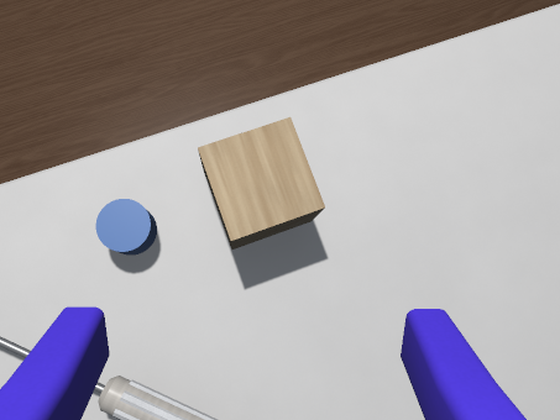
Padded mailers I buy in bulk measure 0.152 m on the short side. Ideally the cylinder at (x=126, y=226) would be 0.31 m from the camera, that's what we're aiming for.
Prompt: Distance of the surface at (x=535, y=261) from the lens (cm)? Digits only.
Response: 29.6

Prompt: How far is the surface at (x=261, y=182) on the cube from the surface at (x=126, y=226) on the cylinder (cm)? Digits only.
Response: 7.4

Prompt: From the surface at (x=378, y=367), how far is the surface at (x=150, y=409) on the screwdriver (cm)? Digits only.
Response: 12.1

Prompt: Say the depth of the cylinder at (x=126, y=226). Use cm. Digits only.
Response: 25.8

